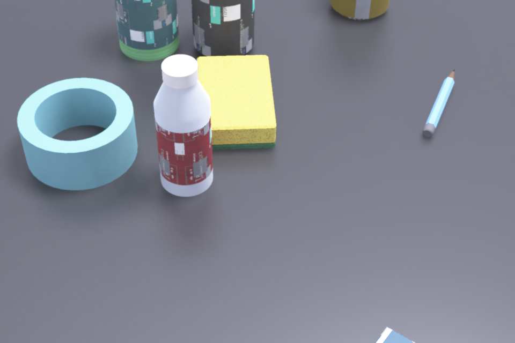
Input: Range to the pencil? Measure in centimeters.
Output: 86 centimeters
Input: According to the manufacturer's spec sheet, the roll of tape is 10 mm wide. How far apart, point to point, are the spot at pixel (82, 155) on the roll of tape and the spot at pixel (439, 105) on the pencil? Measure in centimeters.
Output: 36.2 centimeters
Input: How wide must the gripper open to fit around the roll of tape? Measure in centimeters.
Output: I think there's been a mix-up: it looks like 10.3 centimeters, not 10 mm.
